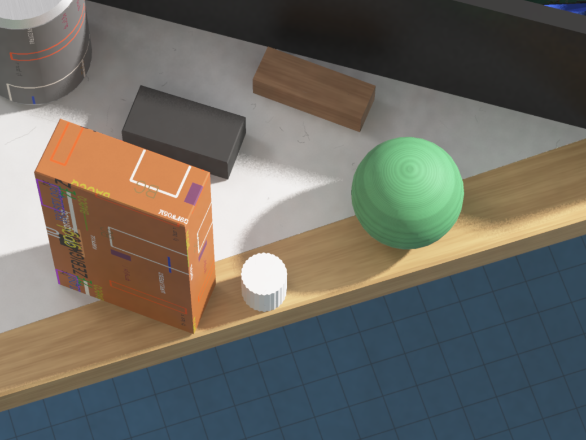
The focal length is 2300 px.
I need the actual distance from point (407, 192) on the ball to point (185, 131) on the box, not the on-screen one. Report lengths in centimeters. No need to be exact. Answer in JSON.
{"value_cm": 16}
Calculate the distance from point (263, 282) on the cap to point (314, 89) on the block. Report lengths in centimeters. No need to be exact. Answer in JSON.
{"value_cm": 14}
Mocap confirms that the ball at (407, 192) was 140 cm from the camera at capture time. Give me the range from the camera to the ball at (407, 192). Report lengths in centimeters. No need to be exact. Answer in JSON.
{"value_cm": 140}
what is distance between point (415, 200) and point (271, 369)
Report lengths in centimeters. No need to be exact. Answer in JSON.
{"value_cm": 85}
